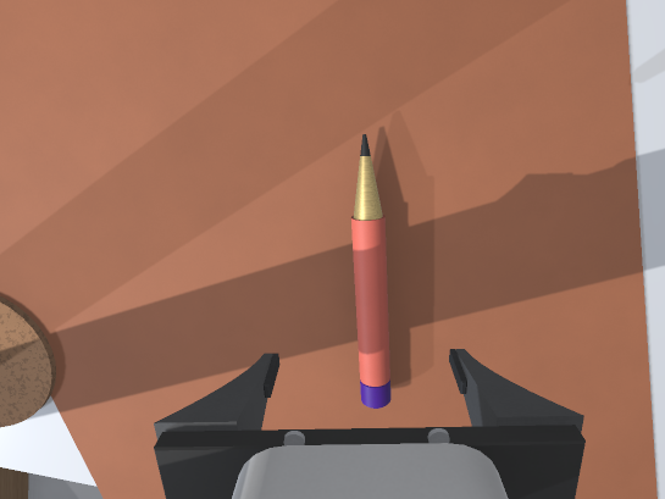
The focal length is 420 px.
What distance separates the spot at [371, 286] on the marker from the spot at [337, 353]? Approx. 0.055 m.
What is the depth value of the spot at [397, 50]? Approx. 0.197 m.
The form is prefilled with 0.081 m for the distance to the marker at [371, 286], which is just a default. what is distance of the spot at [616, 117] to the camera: Approx. 0.199 m.
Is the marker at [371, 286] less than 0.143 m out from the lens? No.
